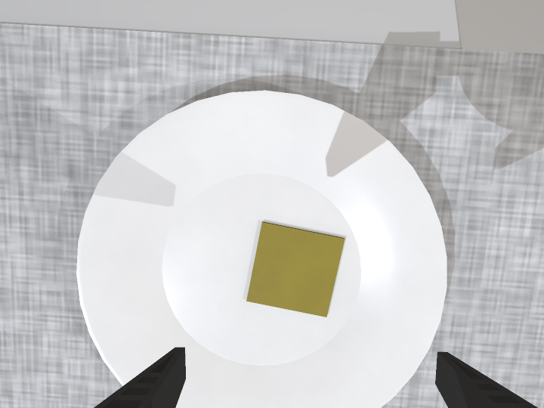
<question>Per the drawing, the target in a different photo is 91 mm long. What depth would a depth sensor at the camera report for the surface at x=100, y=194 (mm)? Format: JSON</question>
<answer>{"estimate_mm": 242}</answer>
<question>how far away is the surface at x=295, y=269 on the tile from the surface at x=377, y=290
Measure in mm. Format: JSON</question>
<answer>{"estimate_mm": 56}</answer>
